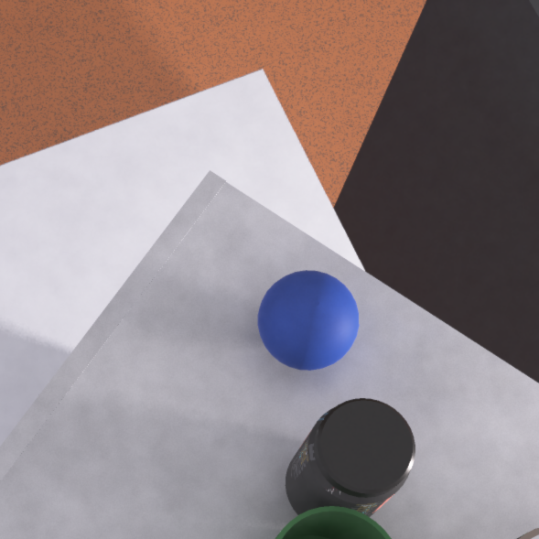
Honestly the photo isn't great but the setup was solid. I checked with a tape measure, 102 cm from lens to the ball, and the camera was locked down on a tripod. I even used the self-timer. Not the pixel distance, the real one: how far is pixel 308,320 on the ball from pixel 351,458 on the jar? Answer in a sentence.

I get 13.3 cm.

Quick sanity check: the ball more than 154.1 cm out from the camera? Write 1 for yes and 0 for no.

0

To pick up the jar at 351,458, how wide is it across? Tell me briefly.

7 cm wide.

